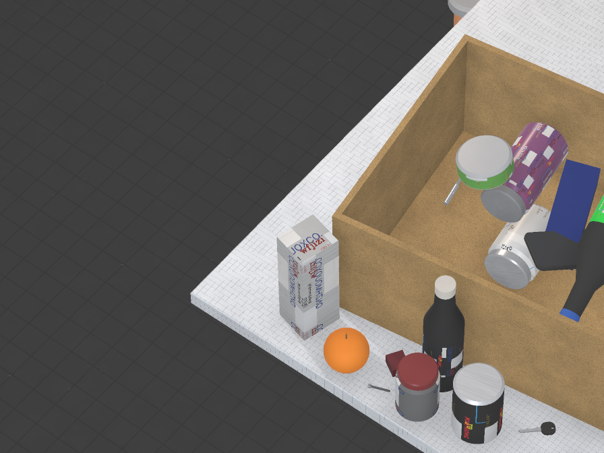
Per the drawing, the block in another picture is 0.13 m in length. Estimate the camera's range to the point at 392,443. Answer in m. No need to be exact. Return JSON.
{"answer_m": 5.3}
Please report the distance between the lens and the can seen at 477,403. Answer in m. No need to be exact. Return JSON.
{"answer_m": 4.1}
